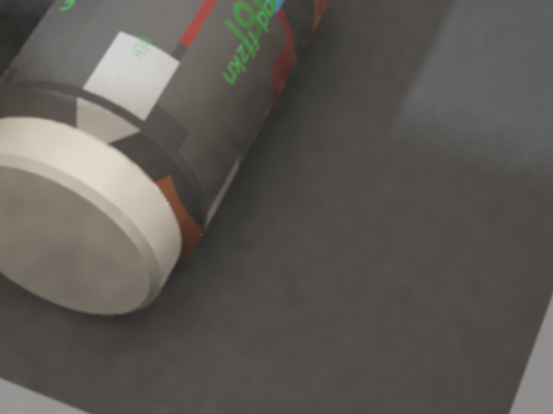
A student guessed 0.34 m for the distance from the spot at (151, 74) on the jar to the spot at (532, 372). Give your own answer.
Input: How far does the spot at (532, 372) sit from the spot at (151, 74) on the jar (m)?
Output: 0.18 m
